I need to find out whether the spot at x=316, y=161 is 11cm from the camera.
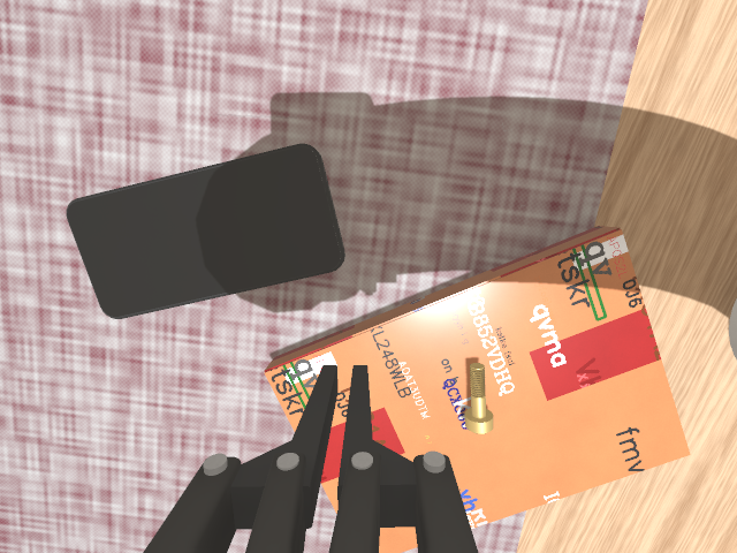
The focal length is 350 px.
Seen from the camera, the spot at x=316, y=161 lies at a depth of 19cm.
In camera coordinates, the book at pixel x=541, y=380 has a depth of 19cm.
